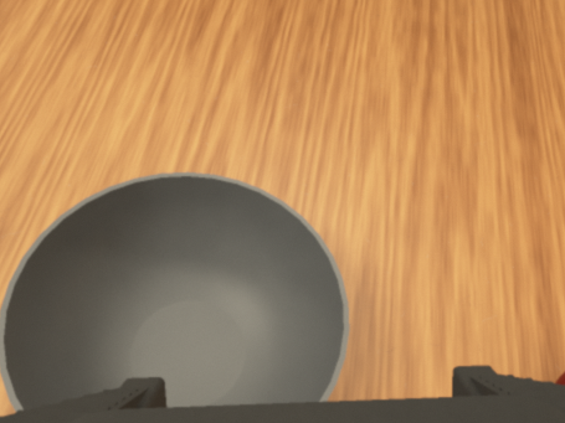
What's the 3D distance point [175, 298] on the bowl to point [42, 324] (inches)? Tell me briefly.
My estimate is 3.2 in.
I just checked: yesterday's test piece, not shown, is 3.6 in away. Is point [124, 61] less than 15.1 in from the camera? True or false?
false
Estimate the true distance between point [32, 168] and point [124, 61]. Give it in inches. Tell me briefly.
4.9 in or so.
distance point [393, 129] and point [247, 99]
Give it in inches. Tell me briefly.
The distance is about 4.9 in.
